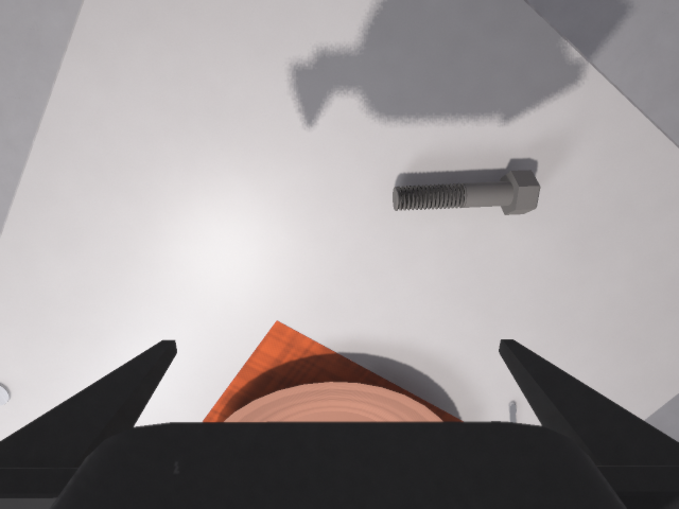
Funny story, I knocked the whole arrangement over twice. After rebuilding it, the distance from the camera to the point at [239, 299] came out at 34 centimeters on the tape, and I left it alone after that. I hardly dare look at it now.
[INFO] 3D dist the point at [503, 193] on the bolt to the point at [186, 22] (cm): 26
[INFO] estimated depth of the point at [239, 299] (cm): 34
